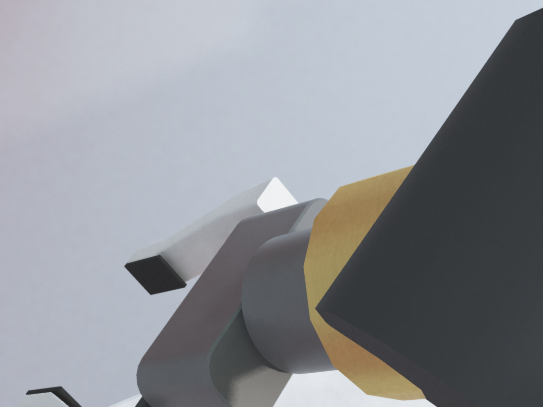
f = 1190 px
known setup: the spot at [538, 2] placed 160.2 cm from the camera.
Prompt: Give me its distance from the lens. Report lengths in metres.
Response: 1.602 m.

